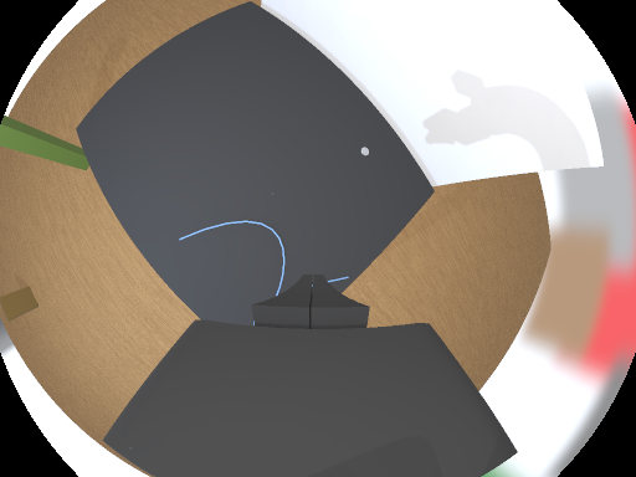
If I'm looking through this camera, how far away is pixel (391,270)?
148.7 cm.
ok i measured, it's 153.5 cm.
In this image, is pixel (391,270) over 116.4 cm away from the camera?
Yes.
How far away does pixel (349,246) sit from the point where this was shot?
45.3 cm.
